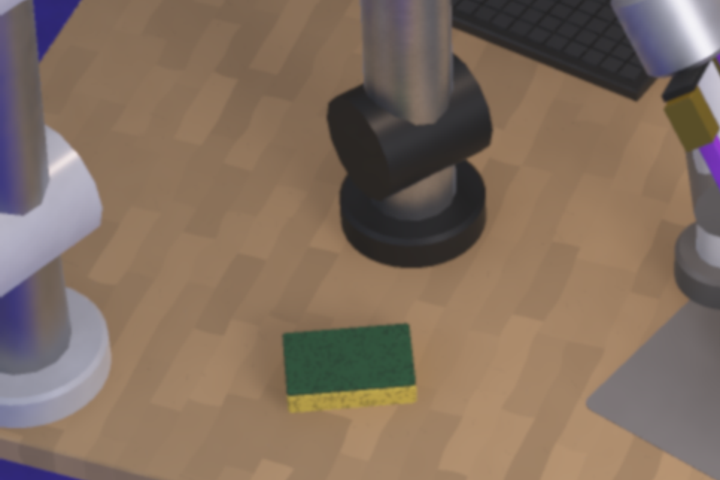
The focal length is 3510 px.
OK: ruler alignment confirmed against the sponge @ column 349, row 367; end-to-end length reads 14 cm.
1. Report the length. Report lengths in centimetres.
14 cm
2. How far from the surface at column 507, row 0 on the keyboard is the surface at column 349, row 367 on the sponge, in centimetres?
64 cm
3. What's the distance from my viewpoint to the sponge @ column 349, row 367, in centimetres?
379 cm
